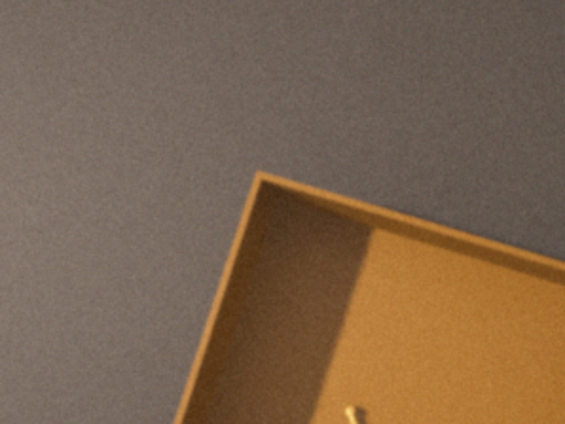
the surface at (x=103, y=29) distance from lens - 303 mm
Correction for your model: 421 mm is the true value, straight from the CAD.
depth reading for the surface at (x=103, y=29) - 421 mm
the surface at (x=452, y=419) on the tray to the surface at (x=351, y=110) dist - 197 mm
